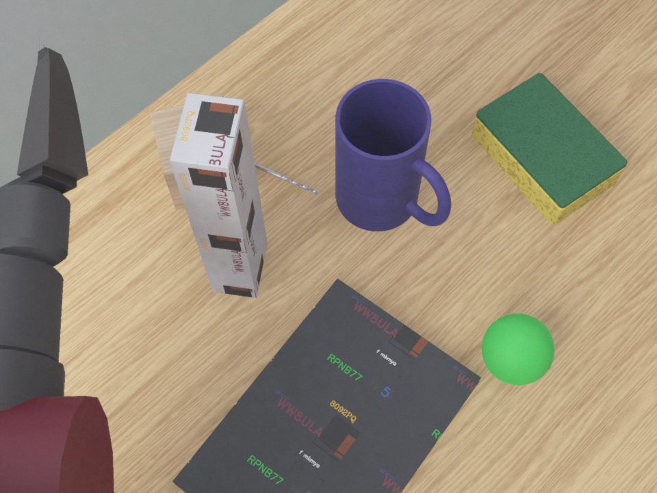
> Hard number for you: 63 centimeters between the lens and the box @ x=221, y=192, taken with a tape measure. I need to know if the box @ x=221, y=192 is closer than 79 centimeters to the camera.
yes
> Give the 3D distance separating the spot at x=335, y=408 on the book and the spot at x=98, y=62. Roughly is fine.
90 centimeters
